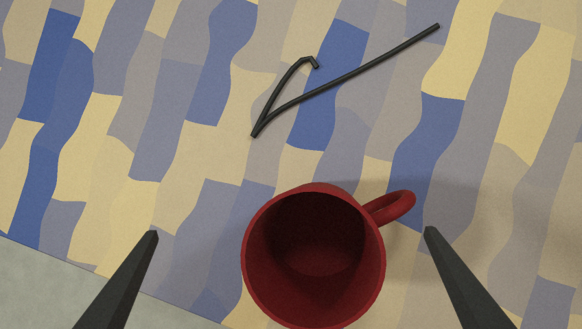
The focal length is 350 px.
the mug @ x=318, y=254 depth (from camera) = 32 cm
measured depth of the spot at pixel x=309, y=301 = 26 cm
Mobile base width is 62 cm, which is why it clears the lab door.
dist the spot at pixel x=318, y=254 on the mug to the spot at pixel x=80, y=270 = 107 cm
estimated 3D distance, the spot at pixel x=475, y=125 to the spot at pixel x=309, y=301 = 21 cm
